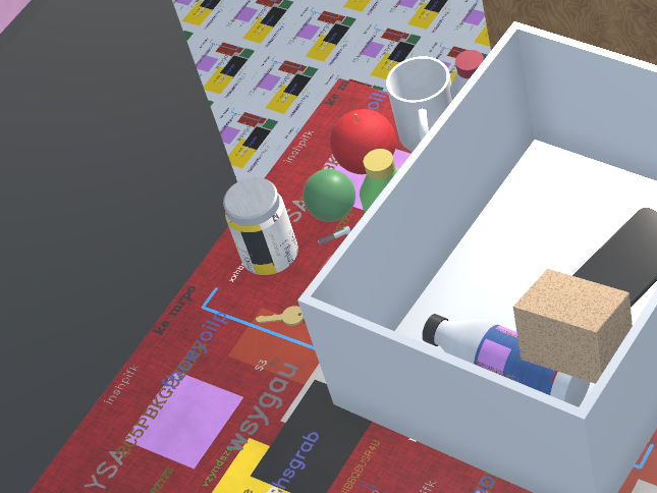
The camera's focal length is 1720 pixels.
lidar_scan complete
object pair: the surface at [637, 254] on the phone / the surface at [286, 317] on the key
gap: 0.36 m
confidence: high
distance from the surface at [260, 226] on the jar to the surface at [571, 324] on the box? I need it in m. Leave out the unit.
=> 0.37
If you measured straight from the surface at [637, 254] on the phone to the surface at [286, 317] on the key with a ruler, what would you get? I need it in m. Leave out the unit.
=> 0.36
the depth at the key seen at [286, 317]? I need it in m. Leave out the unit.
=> 1.75
